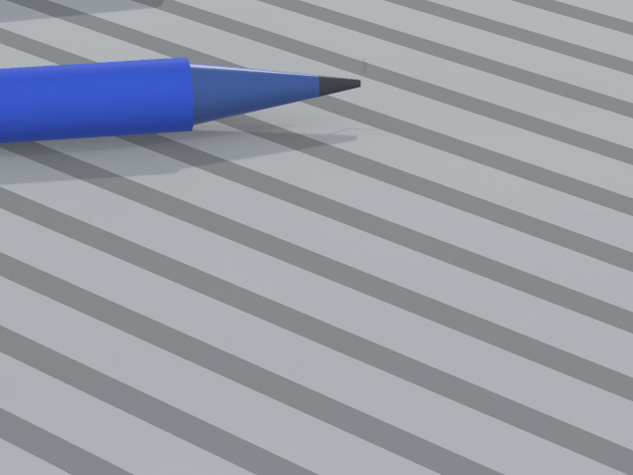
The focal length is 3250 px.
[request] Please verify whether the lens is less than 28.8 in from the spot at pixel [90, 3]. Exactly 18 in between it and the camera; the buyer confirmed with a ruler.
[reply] Yes
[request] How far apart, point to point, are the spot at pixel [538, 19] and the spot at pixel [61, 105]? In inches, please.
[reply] 3.2 in
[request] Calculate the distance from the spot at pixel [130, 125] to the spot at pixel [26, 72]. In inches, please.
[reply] 0.6 in
